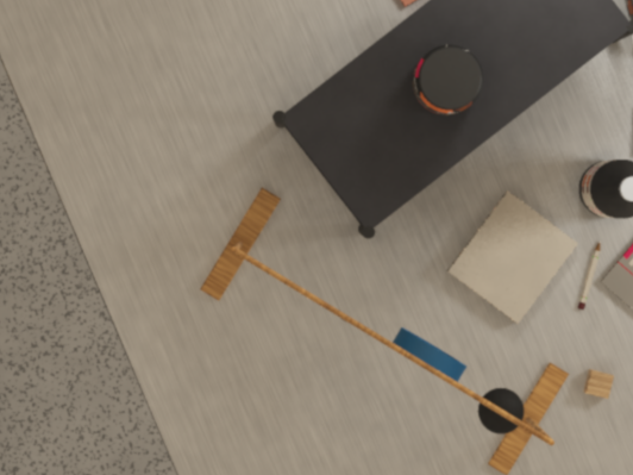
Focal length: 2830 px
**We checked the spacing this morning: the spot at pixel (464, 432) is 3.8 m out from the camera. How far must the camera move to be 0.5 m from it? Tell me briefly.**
Going by the figure you gave, it's 3.3 m.

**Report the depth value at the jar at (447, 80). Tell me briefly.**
The depth is 3.43 m.

